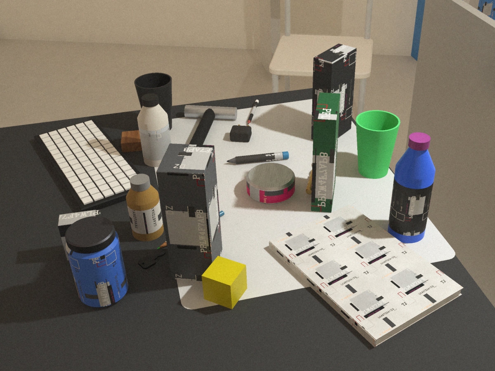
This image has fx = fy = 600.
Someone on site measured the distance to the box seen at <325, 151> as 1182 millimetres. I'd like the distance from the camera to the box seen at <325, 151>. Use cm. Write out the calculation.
Distance = 118.2 cm (your figure)
Answer: 118.2 cm
